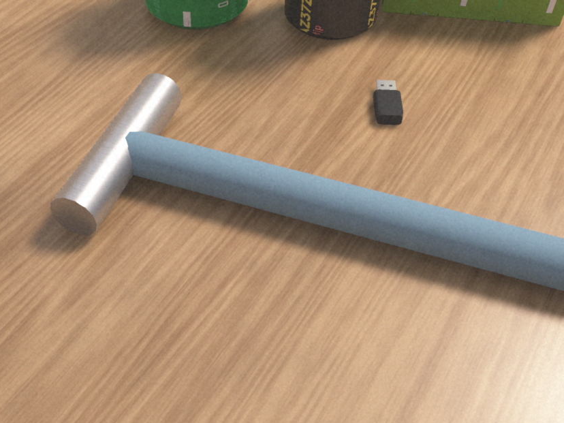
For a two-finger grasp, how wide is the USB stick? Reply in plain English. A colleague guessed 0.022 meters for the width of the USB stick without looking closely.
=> Roughly 0.017 meters.
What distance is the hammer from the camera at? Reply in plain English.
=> 0.373 meters from the camera.
